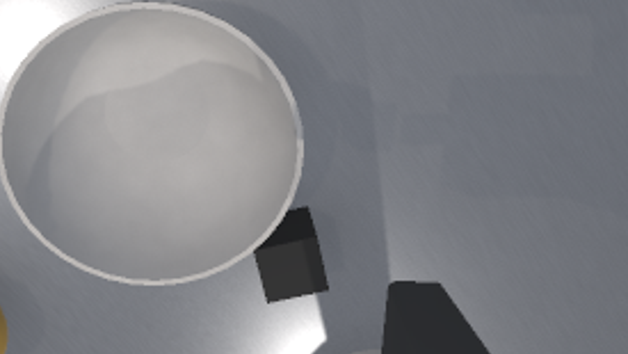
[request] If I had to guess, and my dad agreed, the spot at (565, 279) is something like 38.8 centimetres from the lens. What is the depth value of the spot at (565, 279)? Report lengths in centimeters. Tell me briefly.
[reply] It's about 47.6 centimetres away.
